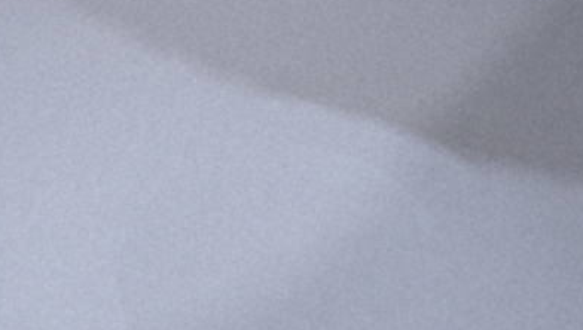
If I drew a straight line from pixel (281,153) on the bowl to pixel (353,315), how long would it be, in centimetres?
4.5
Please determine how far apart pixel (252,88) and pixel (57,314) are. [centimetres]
7.1
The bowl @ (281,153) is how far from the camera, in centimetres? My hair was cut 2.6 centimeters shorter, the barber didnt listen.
84.3
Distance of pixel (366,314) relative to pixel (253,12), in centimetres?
7.5
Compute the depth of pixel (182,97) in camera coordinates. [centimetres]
84.8
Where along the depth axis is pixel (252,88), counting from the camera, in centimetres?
85
